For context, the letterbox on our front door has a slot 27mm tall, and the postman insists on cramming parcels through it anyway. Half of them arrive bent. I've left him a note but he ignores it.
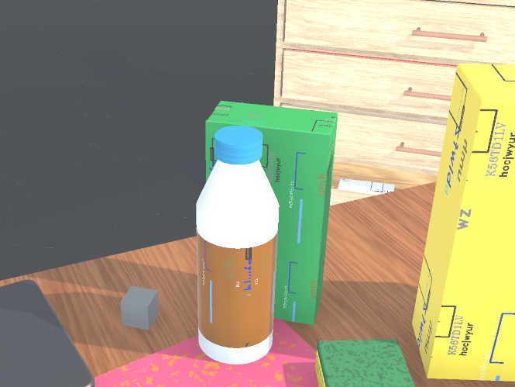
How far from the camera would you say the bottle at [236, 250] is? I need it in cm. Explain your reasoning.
Physical size ≈ 5.2 cm
Edge pixels: (197, 245), (276, 245)
Apparent size = 276 - 197 = 79 px
Focal length ≈ 750 px
Distance = focal length * physical size / apparent size = 750 * 5.2 / 79 = 49.4 cm
